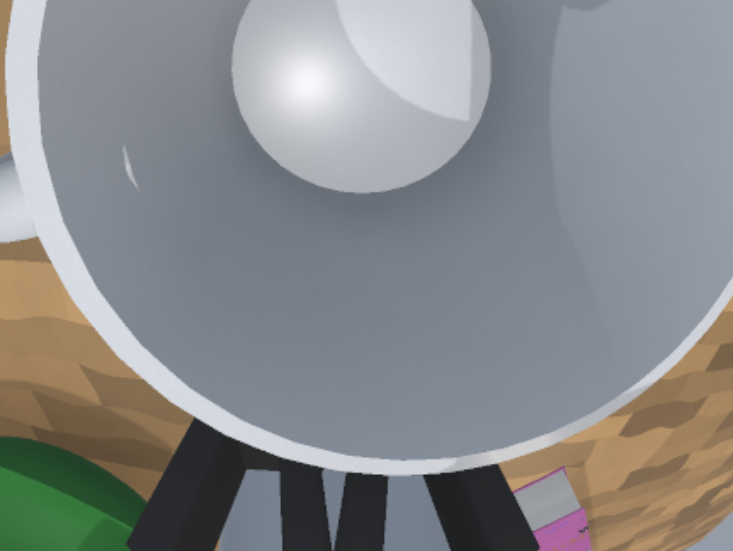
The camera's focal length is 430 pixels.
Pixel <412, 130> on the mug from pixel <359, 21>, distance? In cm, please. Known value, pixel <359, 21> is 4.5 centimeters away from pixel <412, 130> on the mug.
4.5
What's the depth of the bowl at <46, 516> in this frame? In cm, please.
25.9
